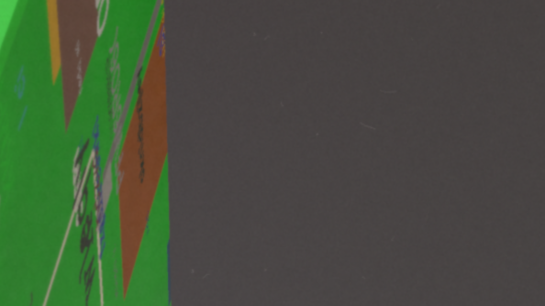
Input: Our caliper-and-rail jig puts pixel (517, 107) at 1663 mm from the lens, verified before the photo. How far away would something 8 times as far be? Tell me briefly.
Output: Going by the figure you gave, it's 13304 mm.
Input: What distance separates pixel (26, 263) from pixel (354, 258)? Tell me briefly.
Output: Straight line: 1257 mm.
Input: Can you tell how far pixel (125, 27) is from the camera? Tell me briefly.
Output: Depth: 366 mm.
